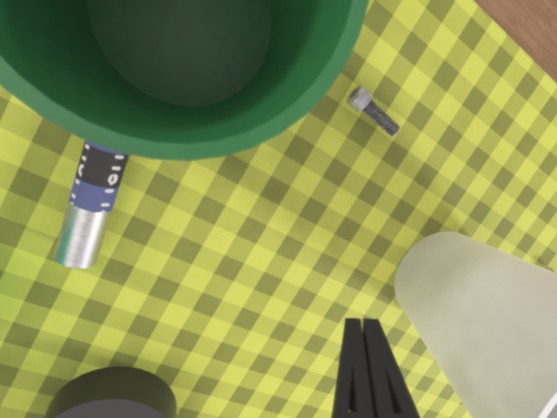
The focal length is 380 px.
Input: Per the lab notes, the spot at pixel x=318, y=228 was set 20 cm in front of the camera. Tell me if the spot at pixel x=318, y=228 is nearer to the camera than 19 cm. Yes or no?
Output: no
